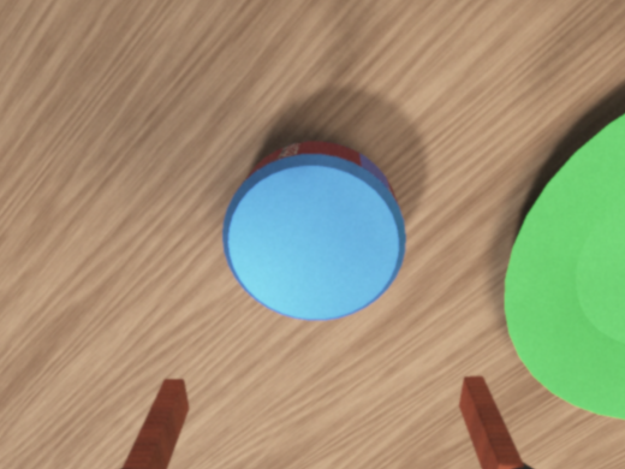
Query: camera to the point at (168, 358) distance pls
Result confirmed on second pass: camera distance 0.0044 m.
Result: I think there's been a mix-up: it looks like 0.266 m, not 0.0044 m.
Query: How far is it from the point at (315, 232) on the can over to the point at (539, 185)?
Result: 0.119 m
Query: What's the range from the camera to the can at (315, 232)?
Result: 0.185 m
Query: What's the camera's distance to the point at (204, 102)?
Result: 0.198 m
